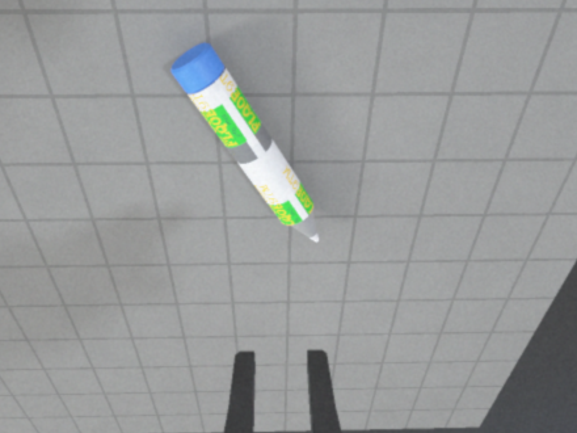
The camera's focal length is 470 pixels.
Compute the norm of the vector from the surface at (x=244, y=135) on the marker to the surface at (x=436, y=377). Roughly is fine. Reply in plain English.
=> approx 26 cm
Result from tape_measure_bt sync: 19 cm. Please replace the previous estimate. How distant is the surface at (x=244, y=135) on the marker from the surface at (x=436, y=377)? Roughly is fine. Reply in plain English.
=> Straight line: 19 cm.
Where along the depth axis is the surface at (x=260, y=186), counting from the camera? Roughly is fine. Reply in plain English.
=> That's 16 cm.
